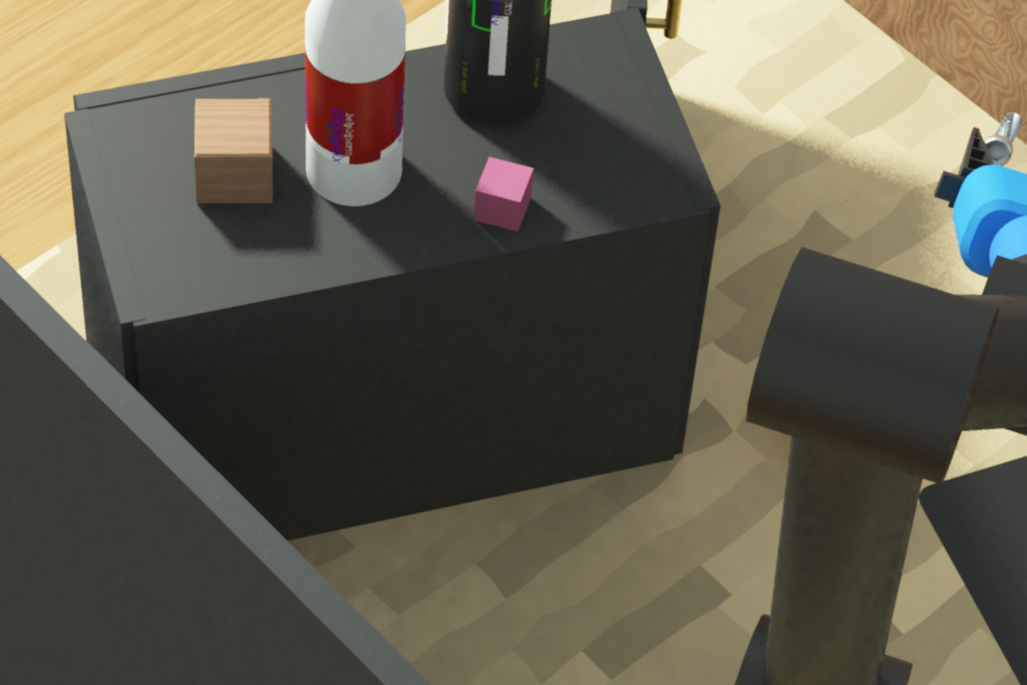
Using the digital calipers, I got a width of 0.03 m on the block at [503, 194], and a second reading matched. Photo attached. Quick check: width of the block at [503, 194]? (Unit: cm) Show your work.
True span ≈ 3.0 cm (your figure)
There's nothing to calculate: the width is 3.0 cm.
